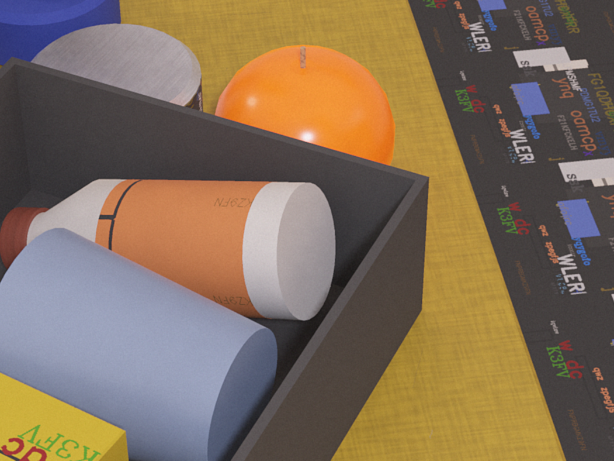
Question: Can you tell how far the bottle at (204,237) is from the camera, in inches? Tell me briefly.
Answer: It's about 28.6 inches away.

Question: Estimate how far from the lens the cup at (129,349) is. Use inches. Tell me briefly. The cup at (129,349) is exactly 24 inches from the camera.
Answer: No need to estimate: it's 24 inches.

